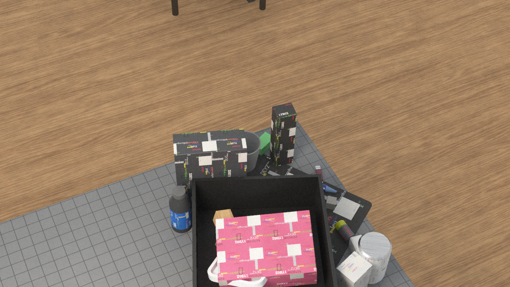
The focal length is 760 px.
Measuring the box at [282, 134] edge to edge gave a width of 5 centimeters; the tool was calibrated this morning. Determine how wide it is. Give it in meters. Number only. 0.05
